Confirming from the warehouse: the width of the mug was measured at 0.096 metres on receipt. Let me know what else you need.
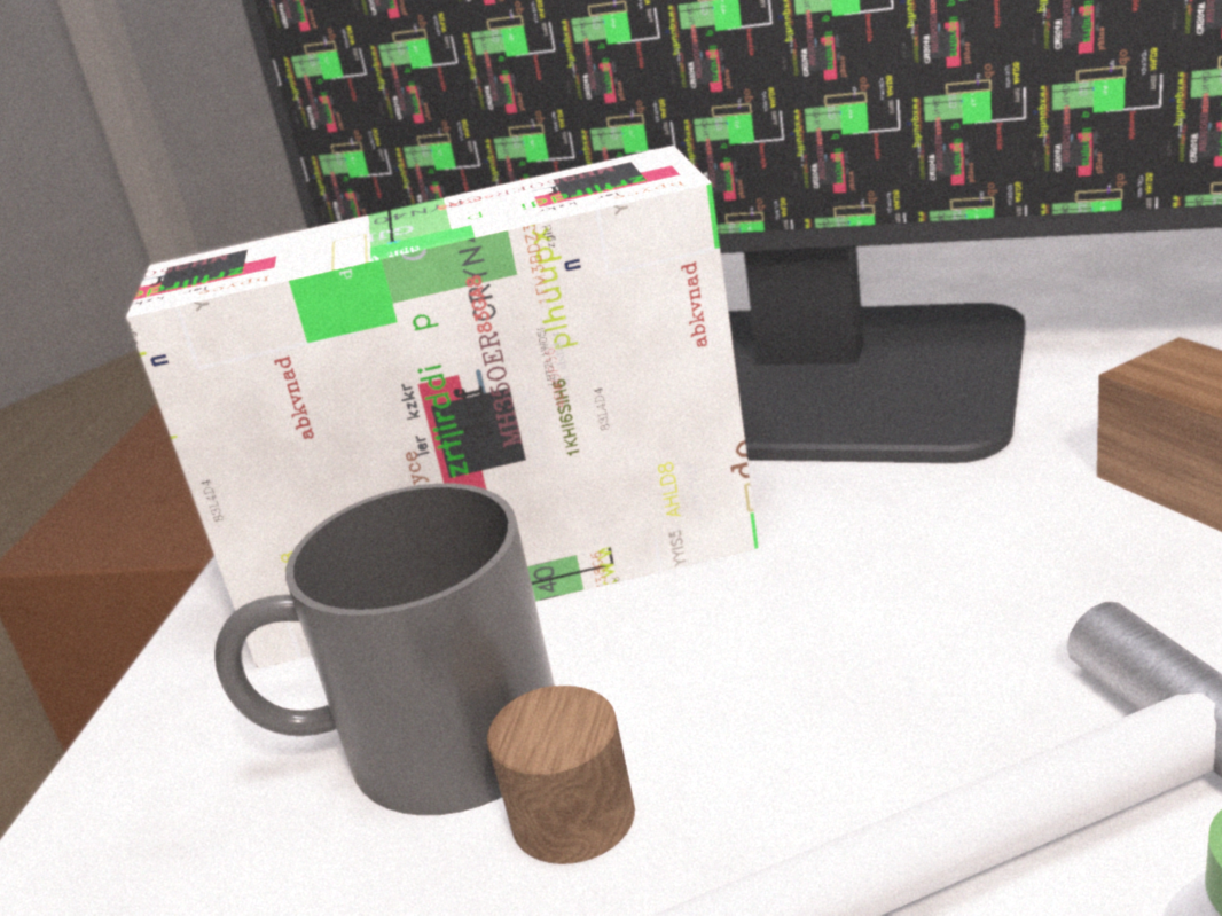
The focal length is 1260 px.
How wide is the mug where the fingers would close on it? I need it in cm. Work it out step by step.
True size = 9.6 cm (as stated)
There's nothing to calculate: the width is 9.6 cm.
